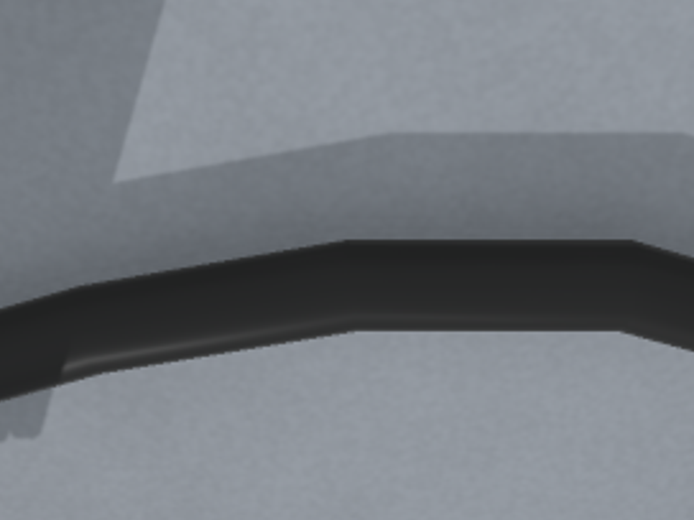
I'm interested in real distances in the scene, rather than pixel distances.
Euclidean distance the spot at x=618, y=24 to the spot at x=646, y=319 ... 0.8 in
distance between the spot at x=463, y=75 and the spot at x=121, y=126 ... 0.9 in
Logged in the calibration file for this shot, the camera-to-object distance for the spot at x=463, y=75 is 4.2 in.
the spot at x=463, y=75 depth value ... 4.2 in
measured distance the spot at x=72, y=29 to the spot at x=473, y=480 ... 1.8 in
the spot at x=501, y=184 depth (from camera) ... 4.4 in
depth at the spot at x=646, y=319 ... 4.3 in
